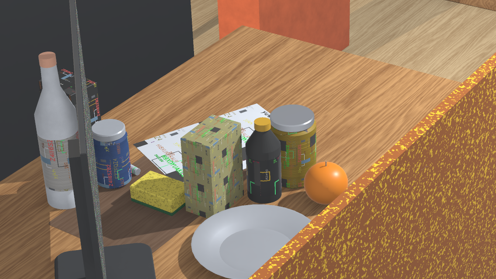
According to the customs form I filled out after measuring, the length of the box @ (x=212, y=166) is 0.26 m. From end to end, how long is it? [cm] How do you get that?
Physical size = 26.0 cm (your figure)
Answer: 26.0 cm
